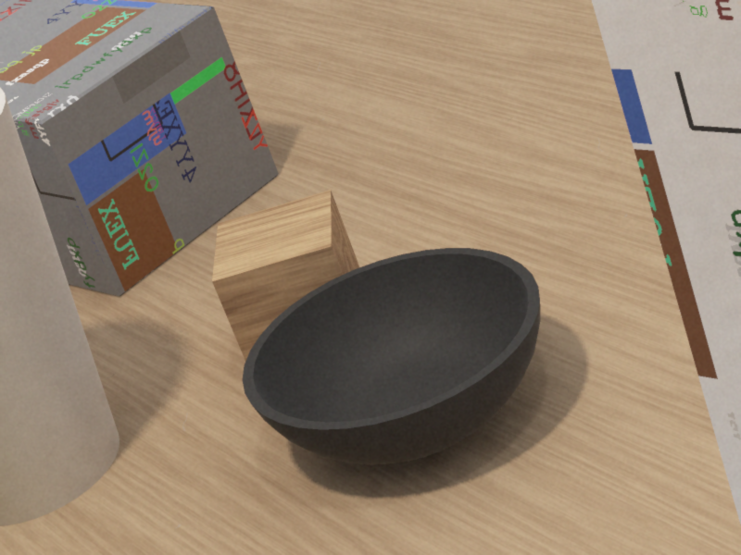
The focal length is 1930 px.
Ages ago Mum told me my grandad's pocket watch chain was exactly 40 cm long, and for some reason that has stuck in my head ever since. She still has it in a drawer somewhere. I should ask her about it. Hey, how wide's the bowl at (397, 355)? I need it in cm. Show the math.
Depth ≈ 48.7 cm
Endpoints: (257, 411), (539, 308)
Size in the image = √((539 - 257)² + (411 - 308)²) = 300 px
Physical size = depth × size in the image / focal length = 48.7 × 300 / 1930 = 7.6 cm
